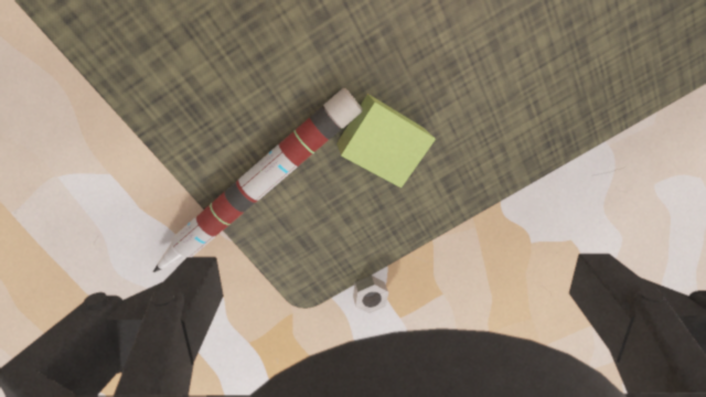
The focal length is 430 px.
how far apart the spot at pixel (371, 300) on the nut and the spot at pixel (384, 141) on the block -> 11.1 centimeters
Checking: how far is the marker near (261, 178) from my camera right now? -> 21.1 centimeters
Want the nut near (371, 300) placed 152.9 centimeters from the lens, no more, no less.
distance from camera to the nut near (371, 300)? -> 27.1 centimeters
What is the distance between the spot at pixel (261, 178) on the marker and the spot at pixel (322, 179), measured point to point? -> 3.5 centimeters
